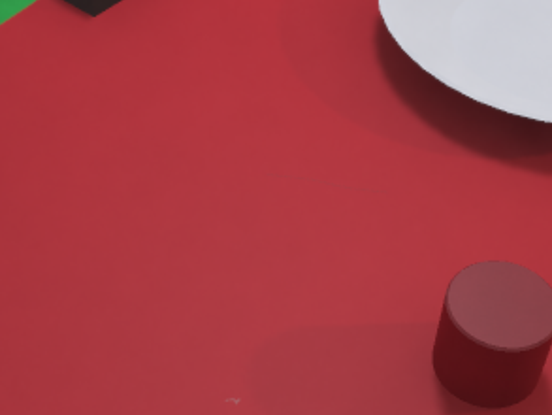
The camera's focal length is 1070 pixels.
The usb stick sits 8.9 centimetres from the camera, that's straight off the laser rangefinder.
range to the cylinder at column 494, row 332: 33.1 centimetres
